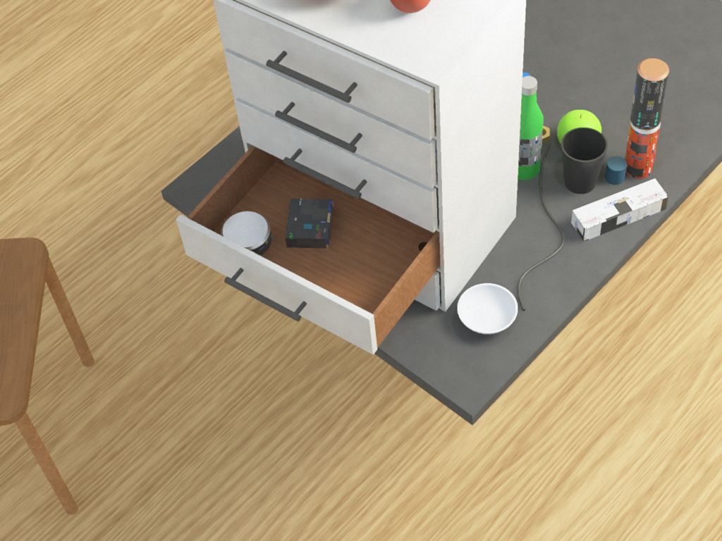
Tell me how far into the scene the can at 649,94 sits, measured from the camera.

about 228 cm

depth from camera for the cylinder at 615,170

about 243 cm

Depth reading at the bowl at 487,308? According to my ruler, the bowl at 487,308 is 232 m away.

Roughly 232 cm. The 232 m figure must have the wrong number or unit.

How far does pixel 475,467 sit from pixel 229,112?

about 124 cm

